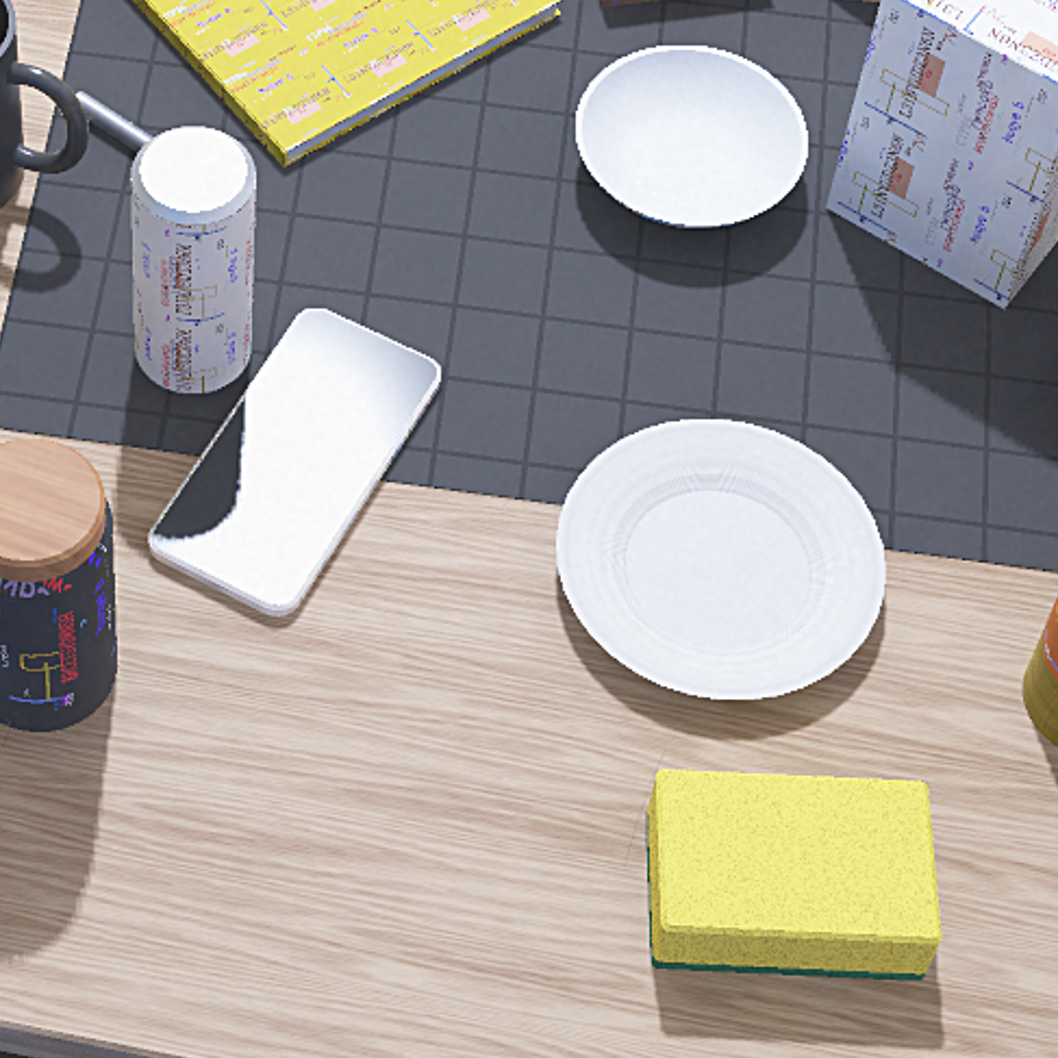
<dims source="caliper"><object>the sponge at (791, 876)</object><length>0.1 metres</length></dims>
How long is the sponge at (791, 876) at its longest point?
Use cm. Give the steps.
Physical size = 10.0 cm, as given
So the length is 10.0 cm.
